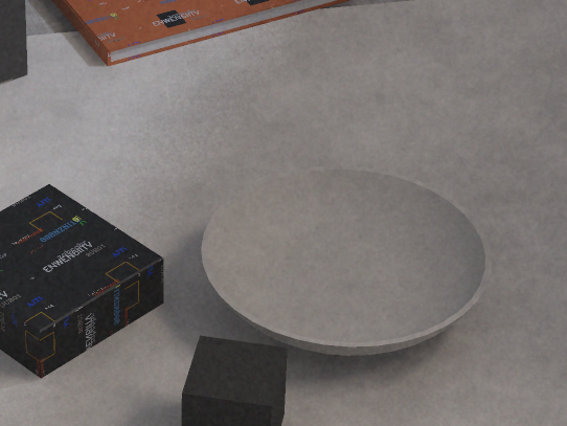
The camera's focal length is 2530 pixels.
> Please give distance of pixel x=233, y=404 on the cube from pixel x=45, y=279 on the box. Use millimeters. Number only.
126
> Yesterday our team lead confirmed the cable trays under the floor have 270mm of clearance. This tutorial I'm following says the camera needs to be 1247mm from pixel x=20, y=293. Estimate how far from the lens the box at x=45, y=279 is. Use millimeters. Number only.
1153
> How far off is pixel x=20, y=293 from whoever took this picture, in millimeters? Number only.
1145
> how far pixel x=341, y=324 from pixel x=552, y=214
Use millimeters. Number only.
142
